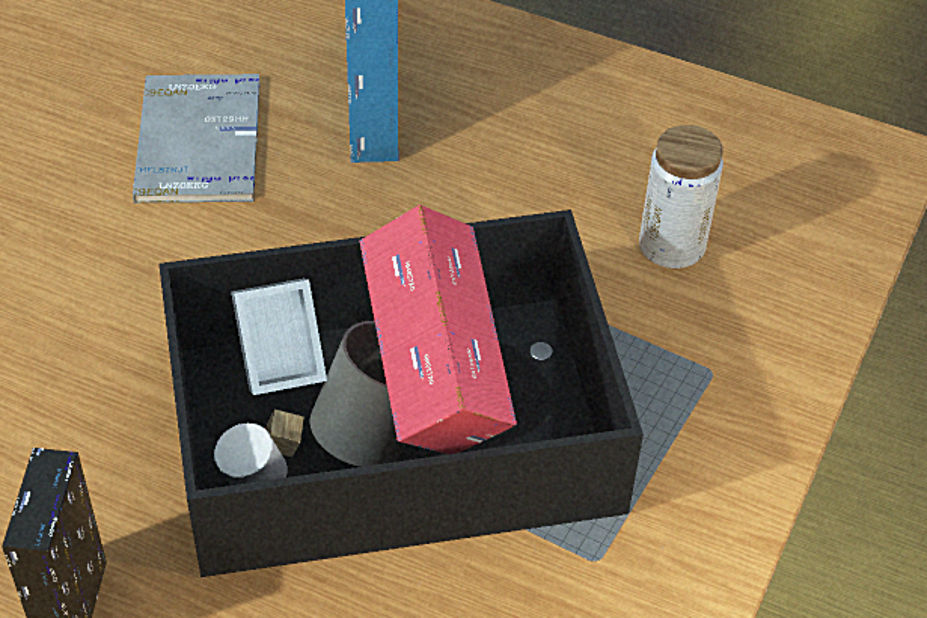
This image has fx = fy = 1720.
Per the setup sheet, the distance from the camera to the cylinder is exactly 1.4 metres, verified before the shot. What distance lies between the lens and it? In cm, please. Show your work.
Depth = 140.0 cm (as stated)
Answer: 140.0 cm
